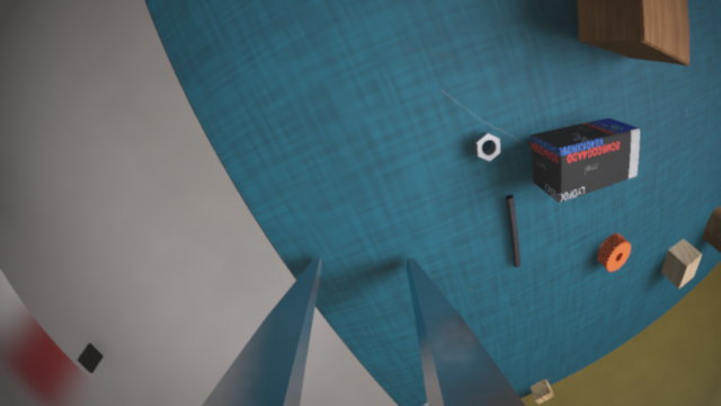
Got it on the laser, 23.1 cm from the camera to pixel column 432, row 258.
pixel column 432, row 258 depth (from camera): 23.1 cm
